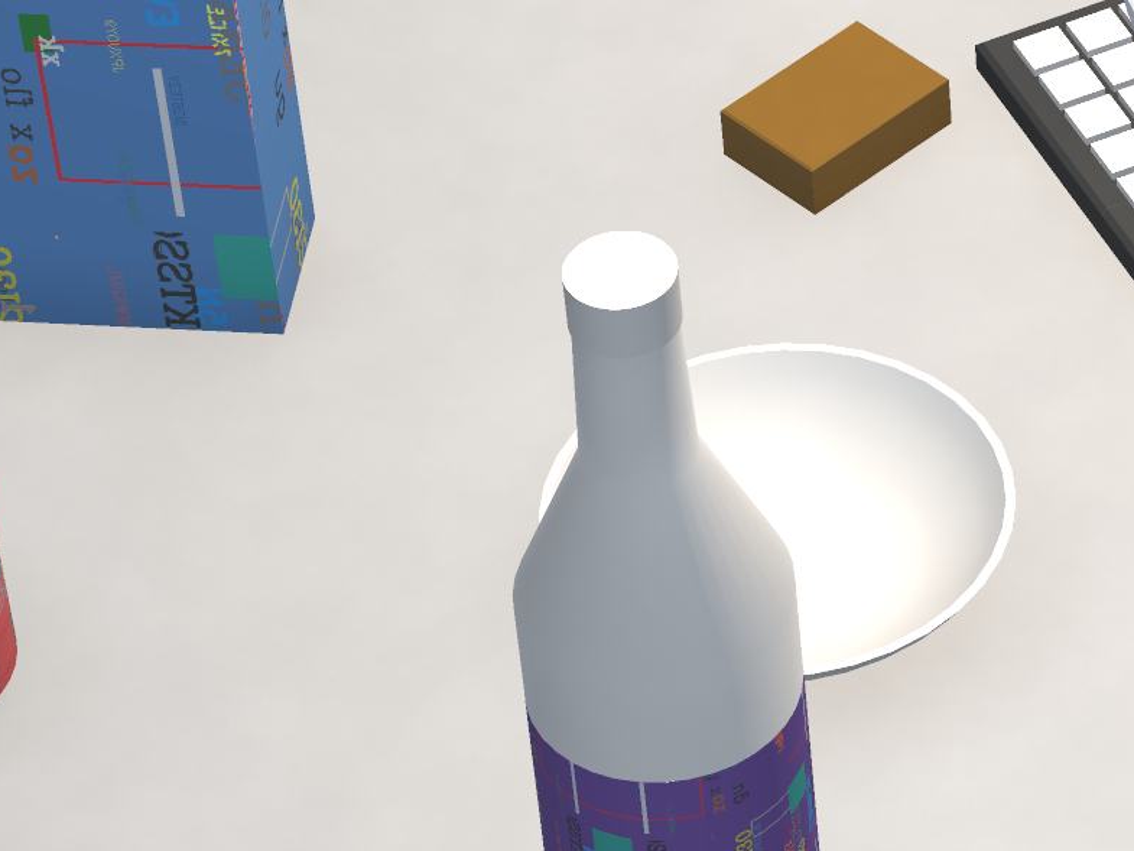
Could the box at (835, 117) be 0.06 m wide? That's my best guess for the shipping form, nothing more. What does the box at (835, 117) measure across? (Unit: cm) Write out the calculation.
Depth ≈ 232.1 cm
Edge pixels: (752, 173), (919, 61)
Apparent span = √((919 - 752)² + (173 - 61)²) = 201 px
Focal length ≈ 7200 px
Physical span = depth · apparent span / focal length = 232.1 · 201 / 7200 = 6.5 cm
